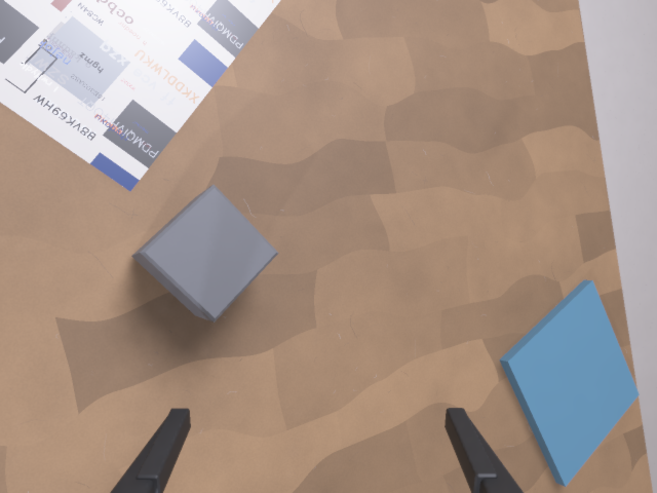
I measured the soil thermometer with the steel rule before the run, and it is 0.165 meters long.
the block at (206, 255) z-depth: 0.171 meters
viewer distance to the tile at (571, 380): 0.3 meters
